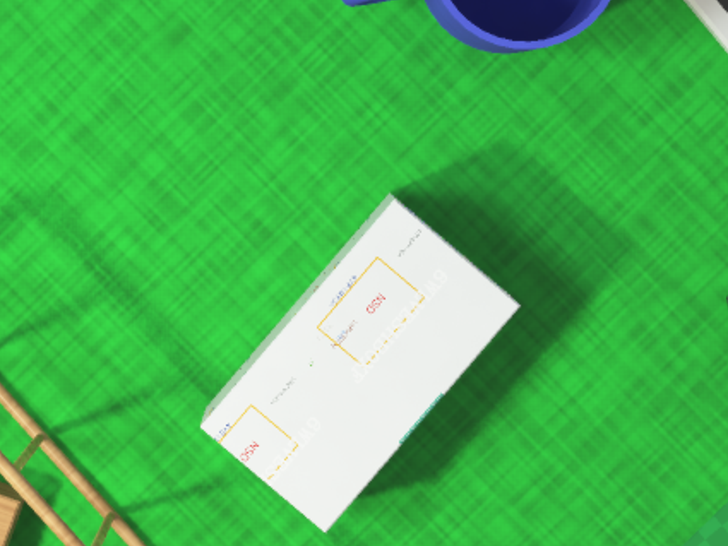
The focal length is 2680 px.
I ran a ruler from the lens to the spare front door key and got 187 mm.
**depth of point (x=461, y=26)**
Roughly 1087 mm.

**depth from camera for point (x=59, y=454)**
Roughly 1191 mm.

